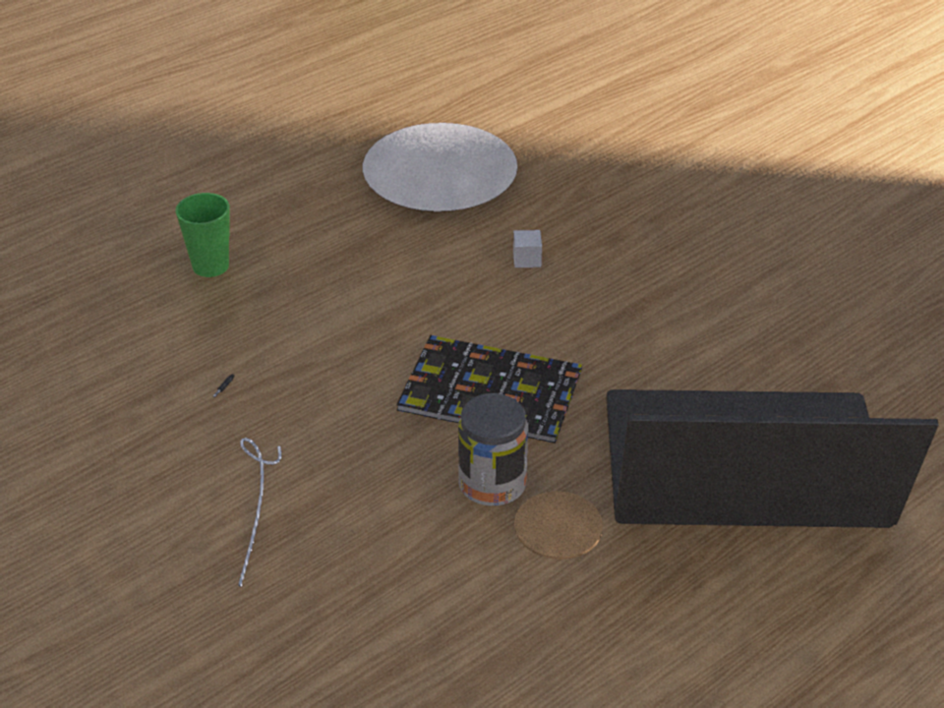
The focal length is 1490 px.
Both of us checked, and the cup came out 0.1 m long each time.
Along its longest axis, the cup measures 0.1 m.
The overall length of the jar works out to 0.1 m.
